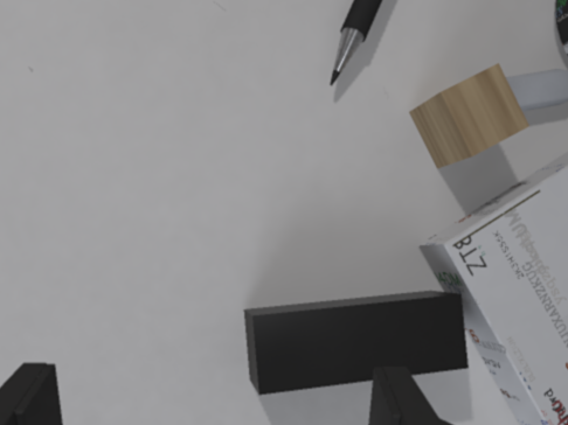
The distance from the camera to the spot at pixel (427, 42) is 0.254 m.
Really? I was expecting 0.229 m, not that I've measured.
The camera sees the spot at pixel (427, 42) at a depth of 0.254 m.
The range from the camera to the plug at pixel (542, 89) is 0.255 m.
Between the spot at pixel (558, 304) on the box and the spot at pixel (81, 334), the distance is 0.202 m.
